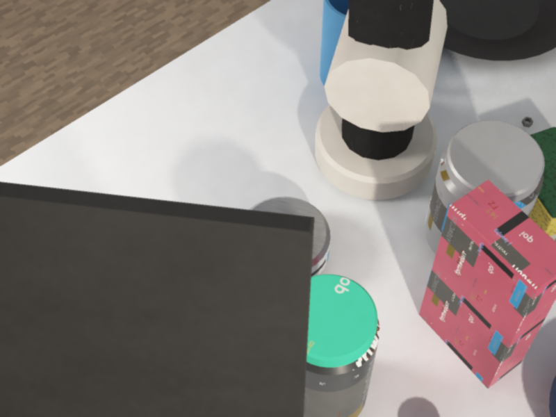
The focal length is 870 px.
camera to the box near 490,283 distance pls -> about 64.8 cm
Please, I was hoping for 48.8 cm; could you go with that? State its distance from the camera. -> about 64.8 cm
